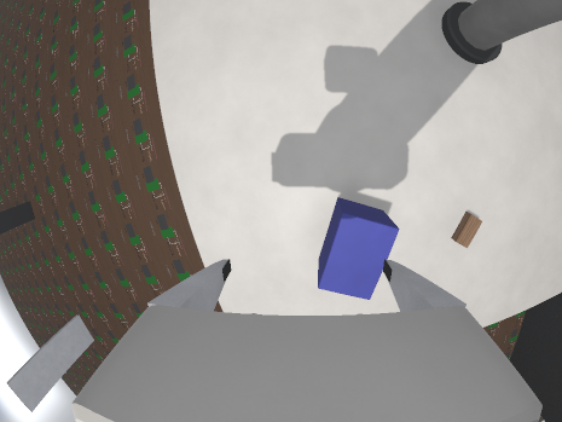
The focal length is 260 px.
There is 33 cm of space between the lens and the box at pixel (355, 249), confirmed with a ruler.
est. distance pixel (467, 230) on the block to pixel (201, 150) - 49 cm.
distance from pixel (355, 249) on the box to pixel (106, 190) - 210 cm.
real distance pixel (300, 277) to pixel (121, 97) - 191 cm.
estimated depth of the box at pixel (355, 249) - 33 cm.
